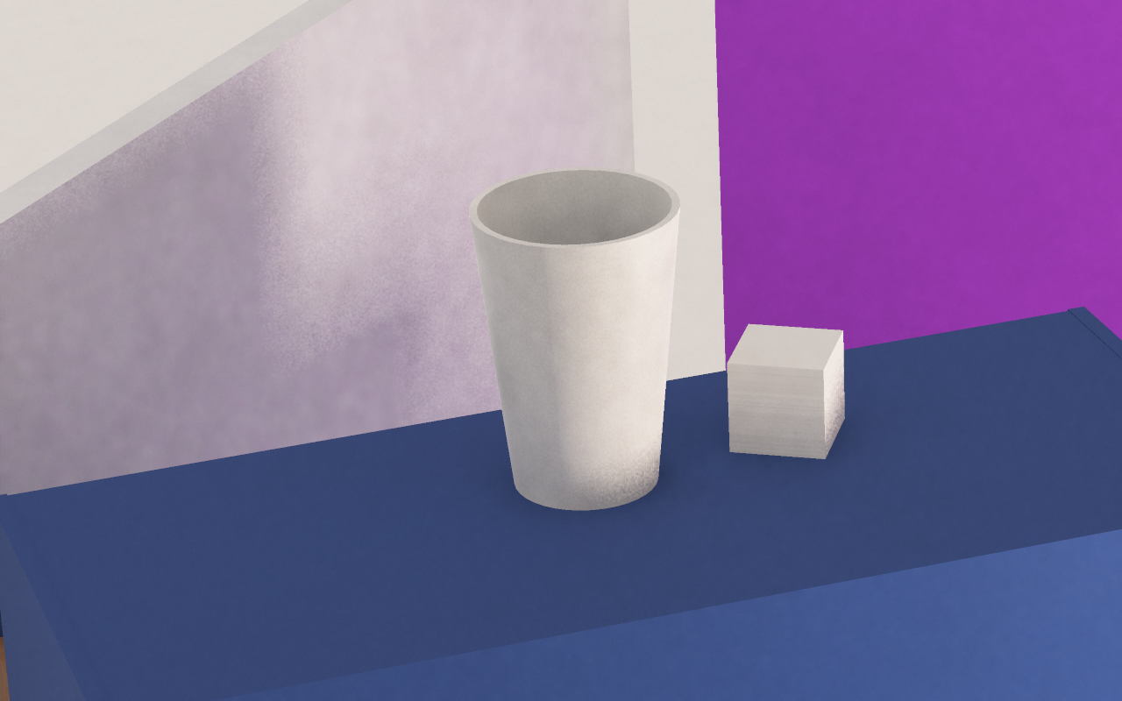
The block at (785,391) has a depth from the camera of 5.6 feet.
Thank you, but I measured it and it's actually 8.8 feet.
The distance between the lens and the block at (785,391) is 8.8 feet.
